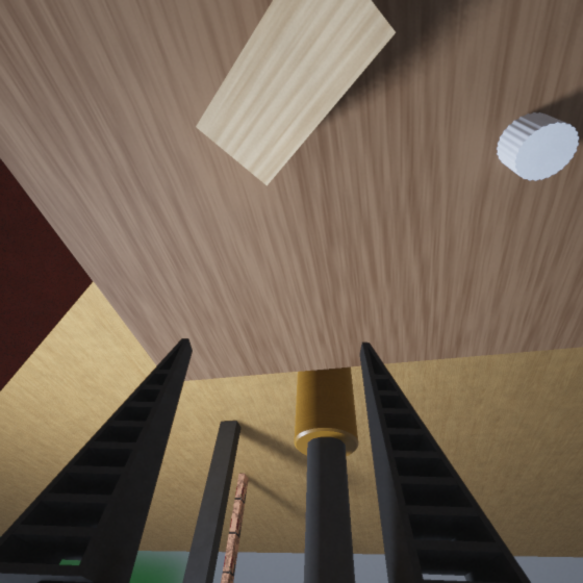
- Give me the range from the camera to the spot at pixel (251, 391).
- It's 66 in away.
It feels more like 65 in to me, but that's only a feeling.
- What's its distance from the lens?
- It's about 66 in away.
